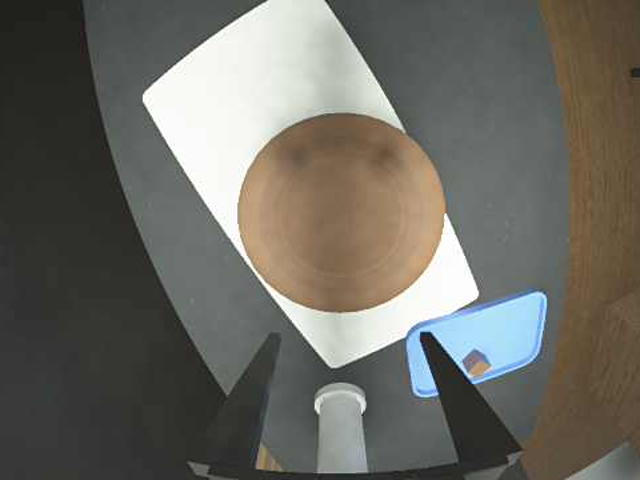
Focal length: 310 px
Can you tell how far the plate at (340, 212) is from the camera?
Looks like 38.2 cm.

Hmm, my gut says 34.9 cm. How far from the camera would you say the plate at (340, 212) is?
Roughly 38.2 cm from the viewpoint.

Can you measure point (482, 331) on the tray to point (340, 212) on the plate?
They're about 30.5 cm apart.

